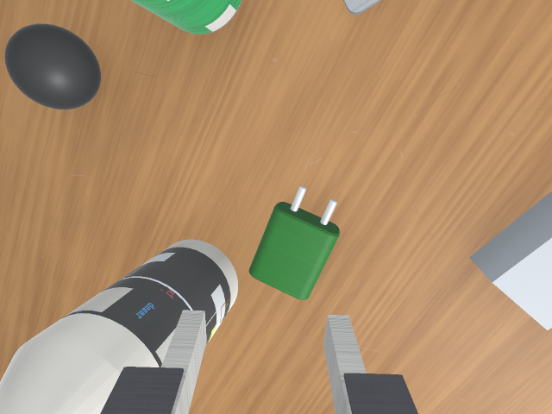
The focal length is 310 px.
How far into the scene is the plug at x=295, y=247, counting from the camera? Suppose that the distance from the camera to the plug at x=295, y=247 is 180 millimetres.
The stated value is 180 millimetres.
